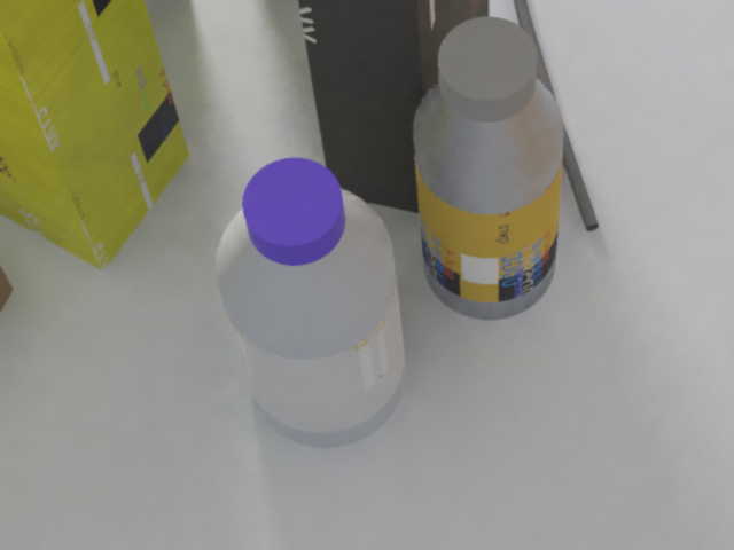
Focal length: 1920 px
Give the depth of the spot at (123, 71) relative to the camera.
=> 25.5in
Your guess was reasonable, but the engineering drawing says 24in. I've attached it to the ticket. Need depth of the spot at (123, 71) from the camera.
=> 24in
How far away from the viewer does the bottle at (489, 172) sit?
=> 22.3in
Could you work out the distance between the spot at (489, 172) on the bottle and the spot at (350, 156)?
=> 3.6in
